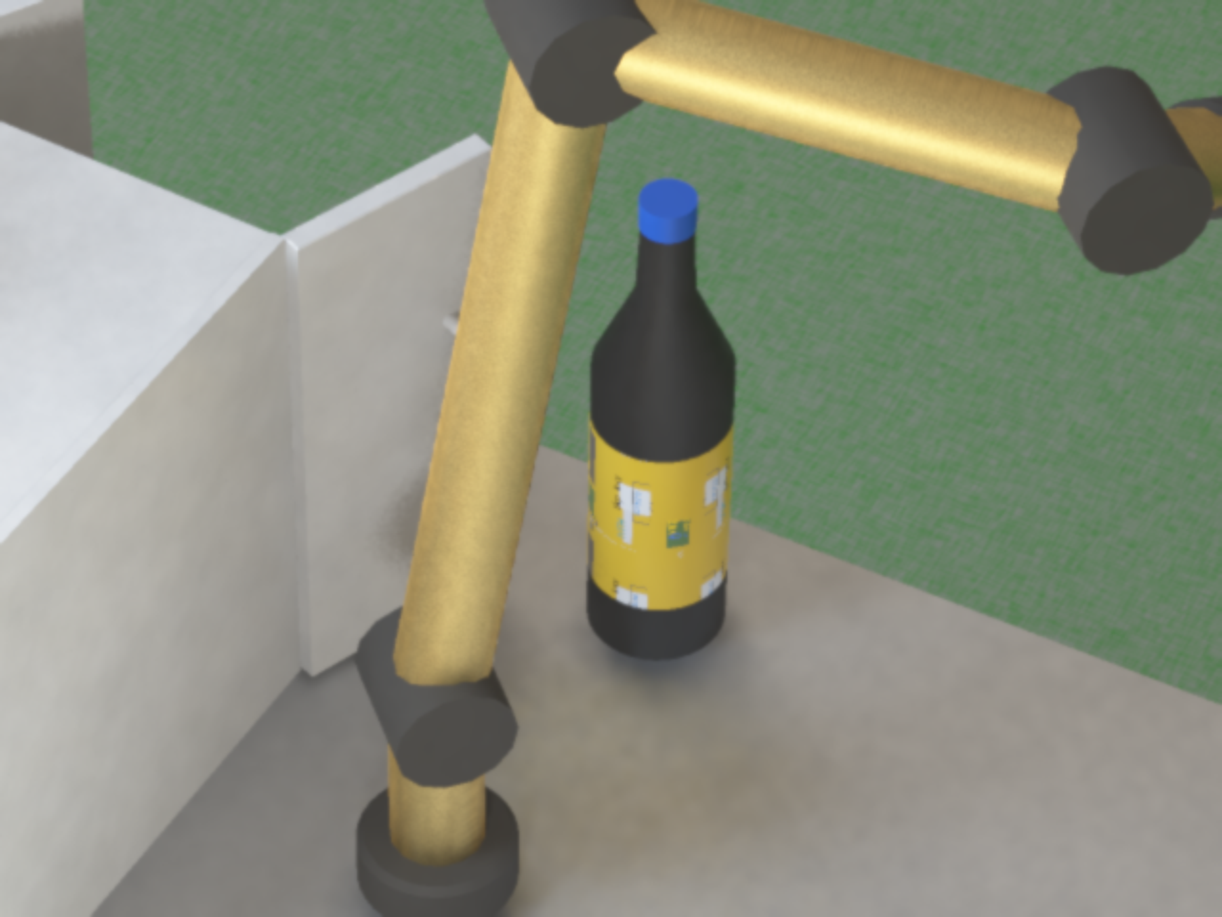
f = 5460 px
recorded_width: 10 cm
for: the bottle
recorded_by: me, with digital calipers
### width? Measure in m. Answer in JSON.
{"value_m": 0.1}

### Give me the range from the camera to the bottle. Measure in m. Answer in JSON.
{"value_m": 3.79}

